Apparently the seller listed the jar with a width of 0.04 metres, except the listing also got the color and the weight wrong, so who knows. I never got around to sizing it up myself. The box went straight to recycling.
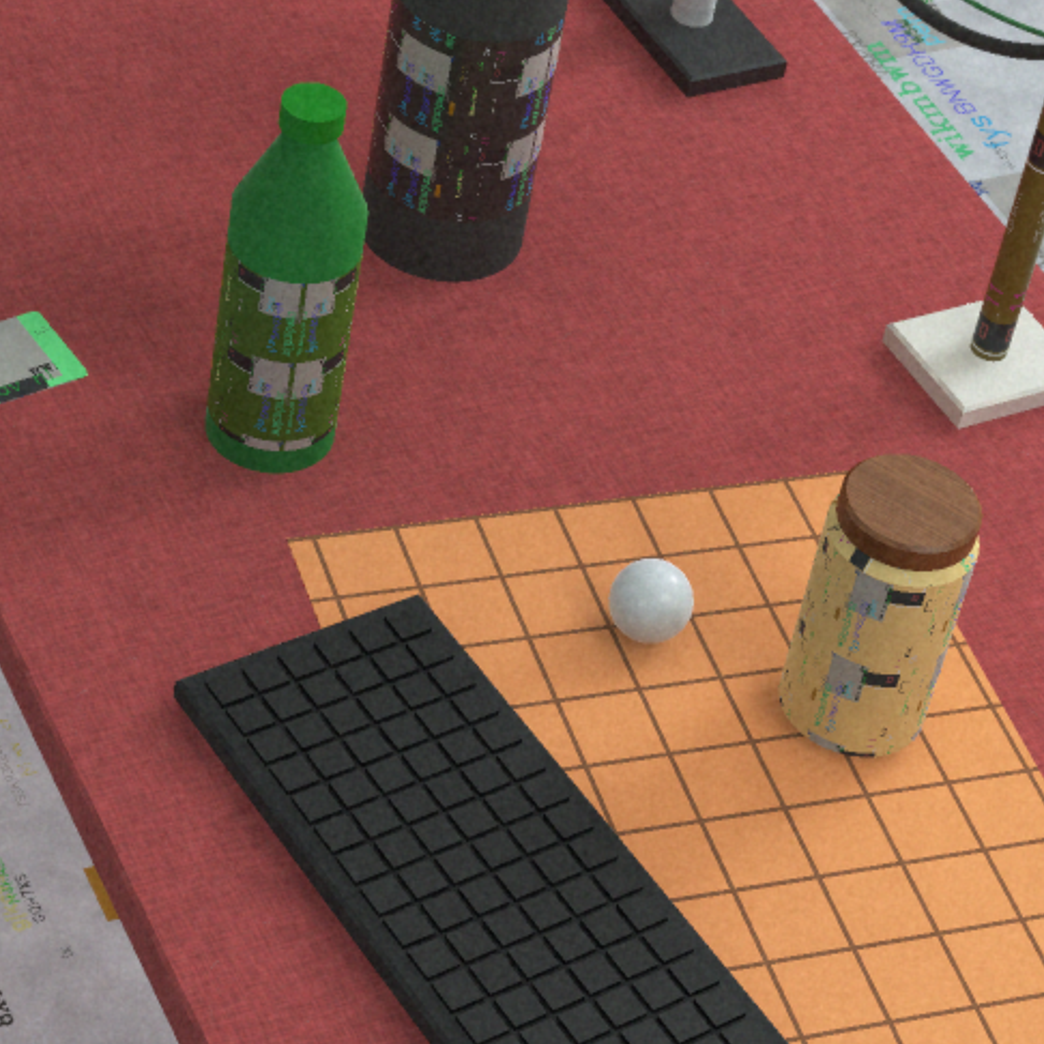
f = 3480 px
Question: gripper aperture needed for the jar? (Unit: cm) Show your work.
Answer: Depth ≈ 154.9 cm
Endpoints: (809, 582), (952, 628)
Size in pixels = √((952 - 809)² + (628 - 582)²) = 150 px
Actual size = depth · size in pixels / focal length = 154.9 · 150 / 3480 = 6.7 cm
